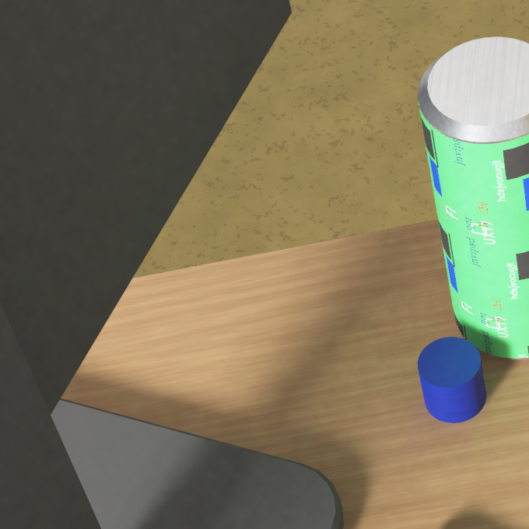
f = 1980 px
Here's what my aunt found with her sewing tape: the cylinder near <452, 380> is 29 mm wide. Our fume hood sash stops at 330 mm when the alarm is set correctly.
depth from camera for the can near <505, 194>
Approx. 873 mm.
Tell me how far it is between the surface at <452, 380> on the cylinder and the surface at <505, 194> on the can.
Approx. 105 mm.
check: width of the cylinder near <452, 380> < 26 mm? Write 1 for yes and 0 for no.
0
